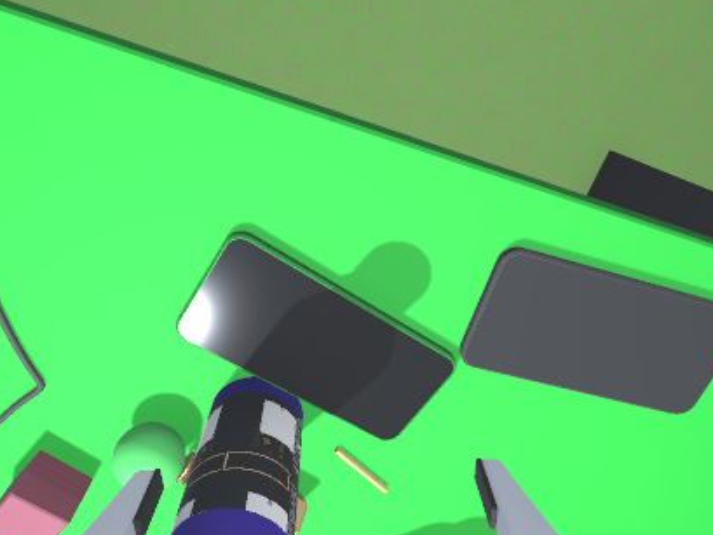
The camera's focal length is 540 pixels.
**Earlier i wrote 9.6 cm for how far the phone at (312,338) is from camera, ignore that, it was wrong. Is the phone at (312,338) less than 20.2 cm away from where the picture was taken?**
no

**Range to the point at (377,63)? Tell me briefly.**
Estimated at 111.7 cm.

